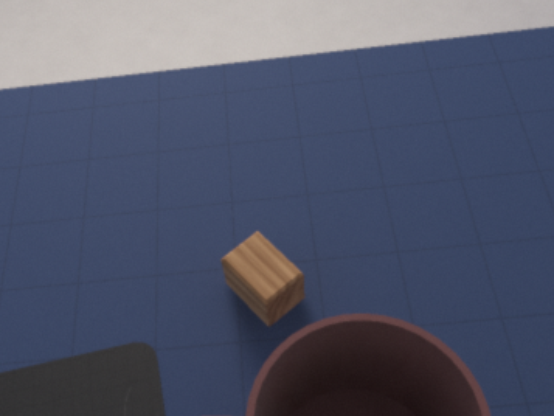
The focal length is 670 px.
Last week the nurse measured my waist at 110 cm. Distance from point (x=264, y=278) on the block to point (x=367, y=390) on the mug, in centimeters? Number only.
7.5
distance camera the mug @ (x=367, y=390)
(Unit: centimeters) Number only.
33.1
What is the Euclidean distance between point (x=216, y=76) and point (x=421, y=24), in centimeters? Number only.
135.2
